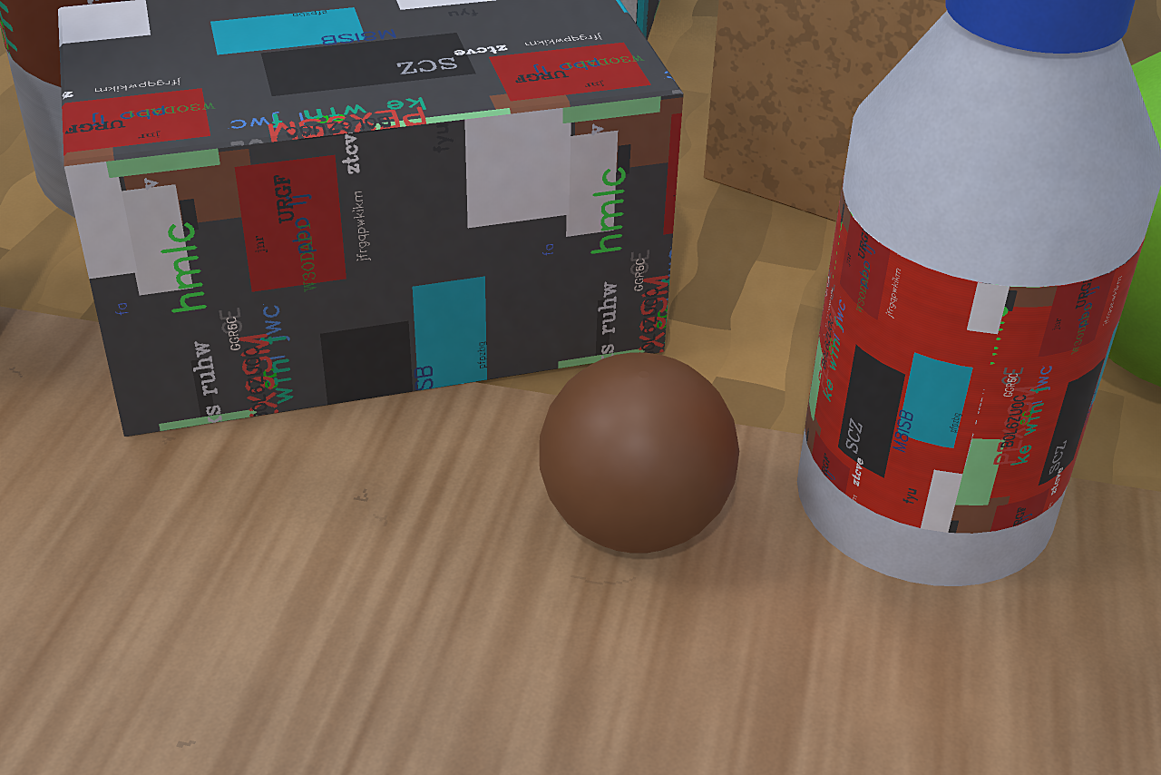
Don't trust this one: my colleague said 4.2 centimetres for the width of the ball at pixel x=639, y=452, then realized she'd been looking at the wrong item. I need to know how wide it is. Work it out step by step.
Distance ~ 29.4 cm
Endpoints: (540, 453), (738, 453)
Size in pixels = 738 - 540 = 198 px
Focal length ~ 1520 px
Physical size = distance * size in pixels / focal length = 29.4 * 198 / 1520 = 3.8 cm
